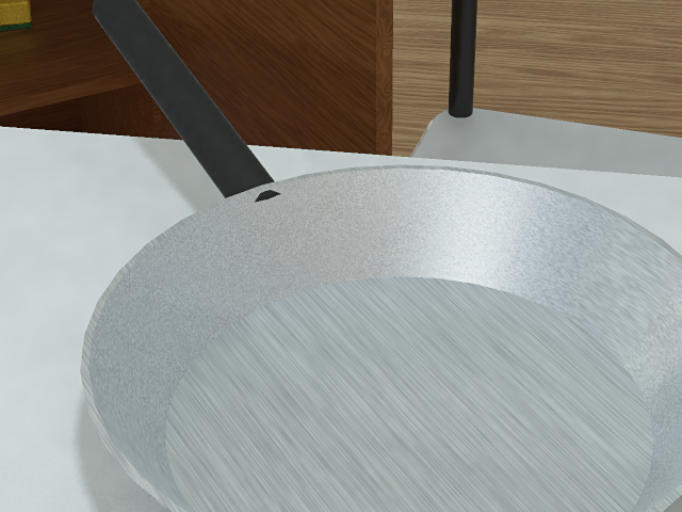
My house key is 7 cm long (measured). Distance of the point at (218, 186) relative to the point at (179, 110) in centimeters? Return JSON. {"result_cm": 4.8}
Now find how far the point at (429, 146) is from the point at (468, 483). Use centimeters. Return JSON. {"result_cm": 104.7}
